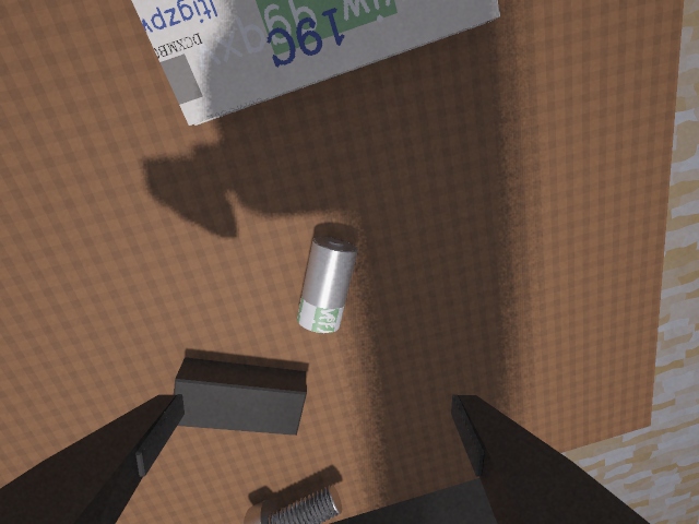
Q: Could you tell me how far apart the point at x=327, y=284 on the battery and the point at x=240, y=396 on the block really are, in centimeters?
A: about 8.7 cm
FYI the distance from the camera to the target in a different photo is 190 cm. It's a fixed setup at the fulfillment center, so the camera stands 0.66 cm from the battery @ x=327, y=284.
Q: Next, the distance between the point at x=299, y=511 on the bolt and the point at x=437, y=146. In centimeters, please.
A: about 25.8 cm
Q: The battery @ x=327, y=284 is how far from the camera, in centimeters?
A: That 0.66 cm doesn't fit this picture. I'd estimate 21.1 cm.
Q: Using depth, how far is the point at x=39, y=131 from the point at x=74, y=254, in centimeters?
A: about 6.4 cm
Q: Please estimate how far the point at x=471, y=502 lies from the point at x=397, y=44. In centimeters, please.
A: about 65.8 cm
